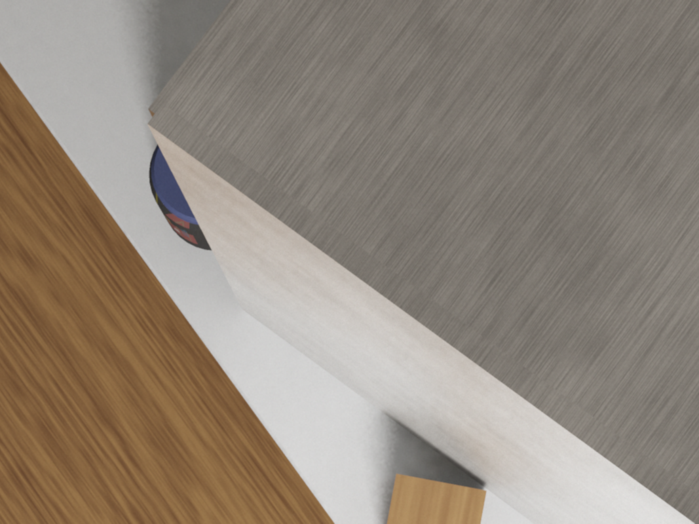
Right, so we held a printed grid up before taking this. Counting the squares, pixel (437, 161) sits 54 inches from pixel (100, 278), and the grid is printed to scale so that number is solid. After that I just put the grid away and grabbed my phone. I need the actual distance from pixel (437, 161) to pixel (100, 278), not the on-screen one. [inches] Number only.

54

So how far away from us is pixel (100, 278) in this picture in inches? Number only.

95.3

